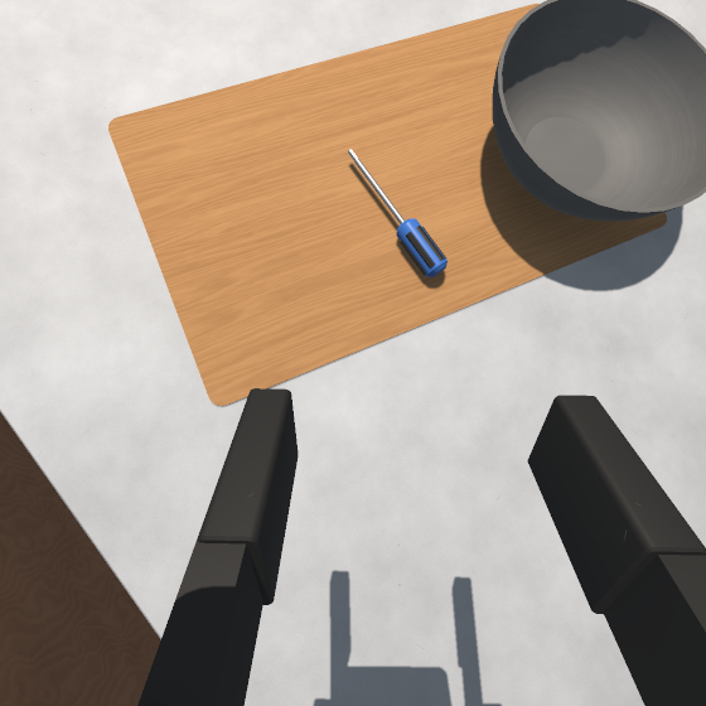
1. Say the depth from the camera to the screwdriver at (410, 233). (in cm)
29 cm
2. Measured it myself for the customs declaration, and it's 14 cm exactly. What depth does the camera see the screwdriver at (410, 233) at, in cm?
14 cm
